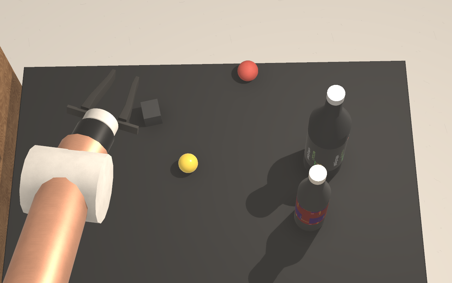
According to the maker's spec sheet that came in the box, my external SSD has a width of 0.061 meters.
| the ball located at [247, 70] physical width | 0.04 meters |
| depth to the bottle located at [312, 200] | 1.48 meters |
